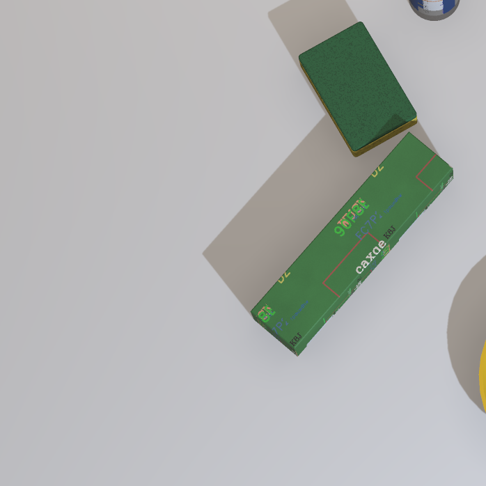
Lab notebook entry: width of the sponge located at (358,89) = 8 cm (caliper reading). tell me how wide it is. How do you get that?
True span = 8.0 cm (as stated)
There's nothing to calculate: the width is 8.0 cm.
